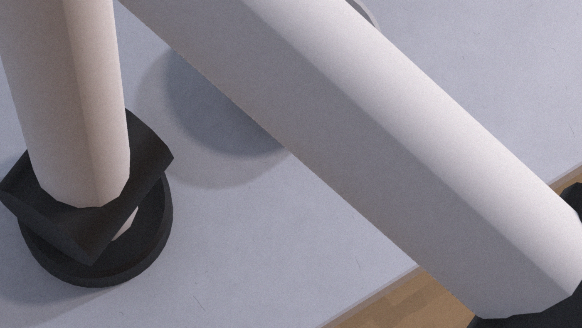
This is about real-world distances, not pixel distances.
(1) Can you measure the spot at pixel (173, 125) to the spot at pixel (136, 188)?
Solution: 142 mm.
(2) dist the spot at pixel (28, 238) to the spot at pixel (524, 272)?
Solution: 621 mm.
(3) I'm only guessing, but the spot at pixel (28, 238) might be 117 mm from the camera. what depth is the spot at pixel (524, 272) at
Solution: 868 mm.
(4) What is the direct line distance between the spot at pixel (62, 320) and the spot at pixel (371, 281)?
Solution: 220 mm.
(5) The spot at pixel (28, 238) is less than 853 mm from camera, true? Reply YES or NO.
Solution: NO.
